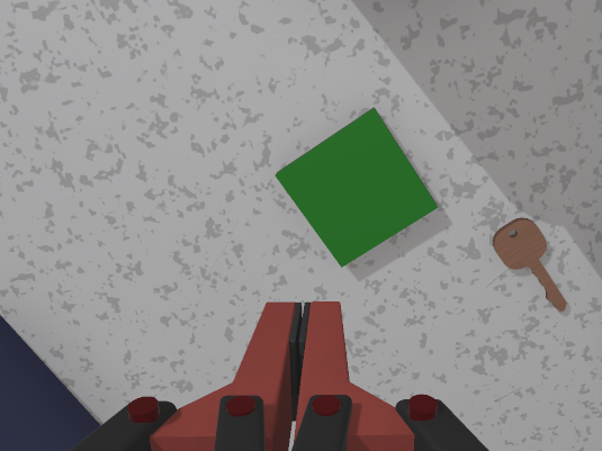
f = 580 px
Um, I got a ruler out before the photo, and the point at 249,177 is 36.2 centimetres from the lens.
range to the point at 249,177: 36.2 centimetres.
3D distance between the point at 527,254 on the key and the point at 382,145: 11.8 centimetres.
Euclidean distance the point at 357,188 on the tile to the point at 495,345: 14.8 centimetres.
